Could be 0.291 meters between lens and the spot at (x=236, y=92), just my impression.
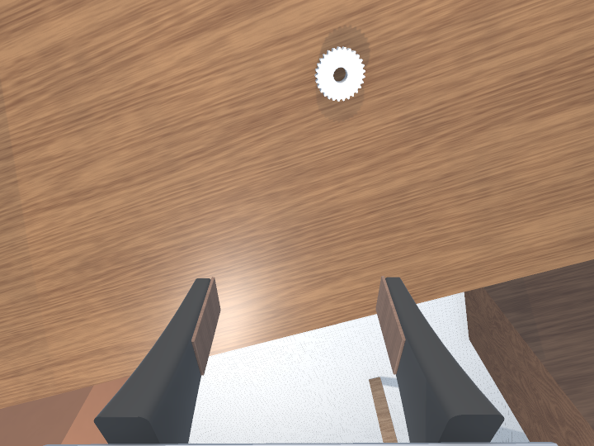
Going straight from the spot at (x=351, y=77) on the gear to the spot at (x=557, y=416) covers 1.151 meters.
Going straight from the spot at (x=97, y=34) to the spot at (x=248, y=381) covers 1.772 meters.
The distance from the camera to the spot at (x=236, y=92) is 0.336 meters.
